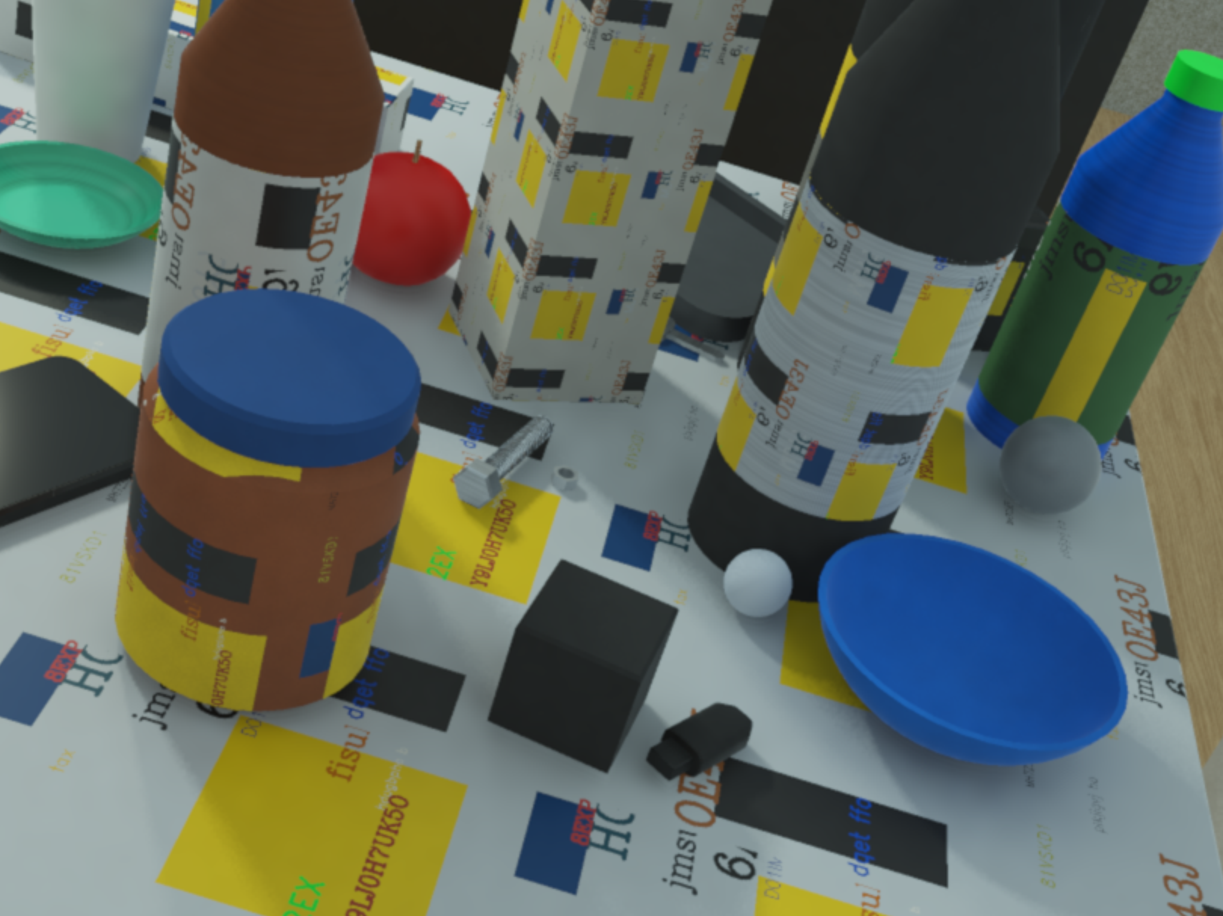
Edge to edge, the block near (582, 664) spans 1.8 inches.
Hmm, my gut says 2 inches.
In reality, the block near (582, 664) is 1.8 inches wide.
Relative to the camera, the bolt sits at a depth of 25.5 inches.
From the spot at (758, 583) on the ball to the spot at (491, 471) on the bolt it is 4.3 inches.
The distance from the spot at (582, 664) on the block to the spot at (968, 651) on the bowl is 7.4 inches.
